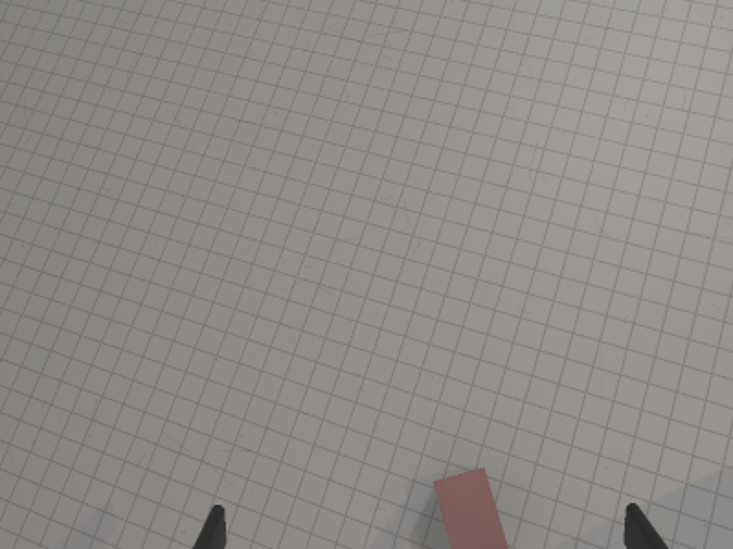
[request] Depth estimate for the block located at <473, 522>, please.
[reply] I'd say 0.28 m.
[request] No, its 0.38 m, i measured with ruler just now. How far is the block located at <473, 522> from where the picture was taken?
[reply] The camera is 0.38 m from the block located at <473, 522>.
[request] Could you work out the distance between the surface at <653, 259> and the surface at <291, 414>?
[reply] I get 0.263 m.
